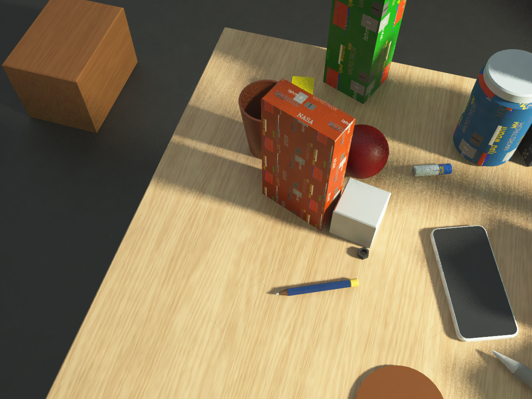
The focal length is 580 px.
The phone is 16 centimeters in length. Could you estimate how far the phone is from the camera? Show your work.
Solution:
Actual span = 16.0 cm, as given
Edge pixels: (459, 226), (489, 339)
Apparent span = √((489 - 459)² + (339 - 226)²) = 117 px
Distance from the camera = focal length × actual span / apparent span = 580 × 16.0 / 117 = 79.3 cm
